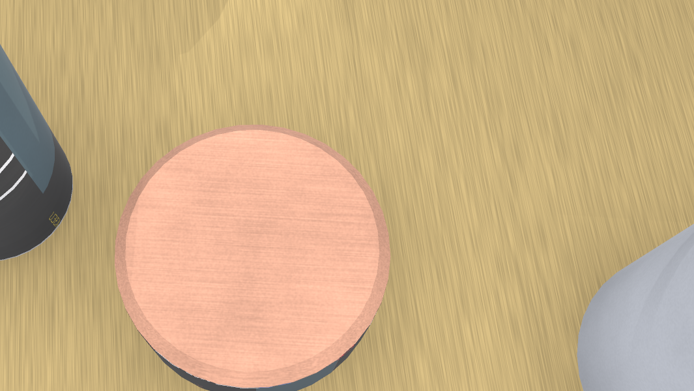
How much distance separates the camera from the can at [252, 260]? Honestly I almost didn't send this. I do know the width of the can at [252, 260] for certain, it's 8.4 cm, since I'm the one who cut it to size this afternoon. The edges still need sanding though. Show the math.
Actual span = 8.4 cm (from the question)
Edge pixels: (157, 355), (349, 162)
Span in the image = sqrt((349 - 157)**2 + (355 - 162)**2) = 272 px
Focal length ~ 750 px
Distance = focal length * actual span / span in the image = 750 * 8.4 / 272 = 23.2 cm
